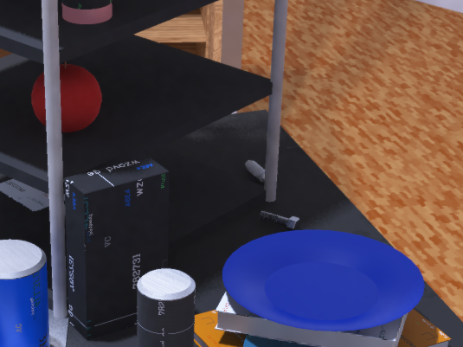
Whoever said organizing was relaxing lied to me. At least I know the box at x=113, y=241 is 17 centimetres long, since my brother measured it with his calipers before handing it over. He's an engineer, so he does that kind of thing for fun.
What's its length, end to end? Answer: 17 centimetres.
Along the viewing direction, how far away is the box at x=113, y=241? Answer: 136 centimetres.
